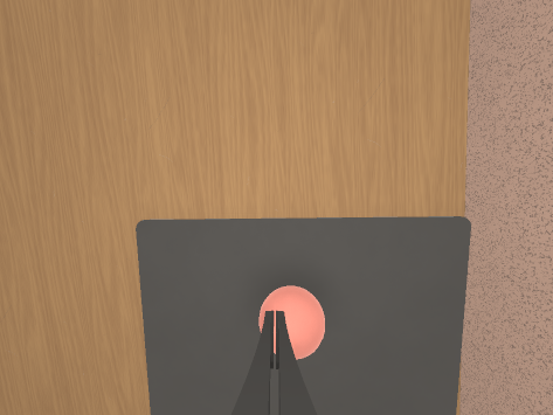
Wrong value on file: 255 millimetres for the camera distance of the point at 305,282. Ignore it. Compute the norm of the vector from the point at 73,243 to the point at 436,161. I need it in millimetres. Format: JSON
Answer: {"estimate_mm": 429}
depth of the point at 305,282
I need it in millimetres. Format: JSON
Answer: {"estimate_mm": 248}
